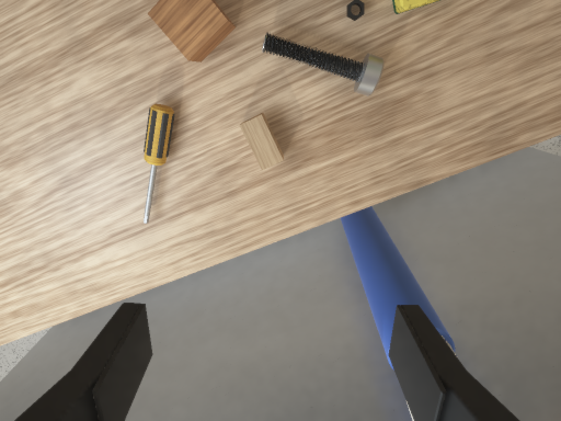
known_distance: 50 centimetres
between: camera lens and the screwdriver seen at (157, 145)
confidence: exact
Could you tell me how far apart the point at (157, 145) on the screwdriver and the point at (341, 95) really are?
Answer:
26.6 centimetres
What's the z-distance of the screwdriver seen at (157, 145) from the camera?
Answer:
50 centimetres
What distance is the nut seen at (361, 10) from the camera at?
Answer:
45.4 centimetres
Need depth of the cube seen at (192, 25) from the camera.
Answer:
41.4 centimetres
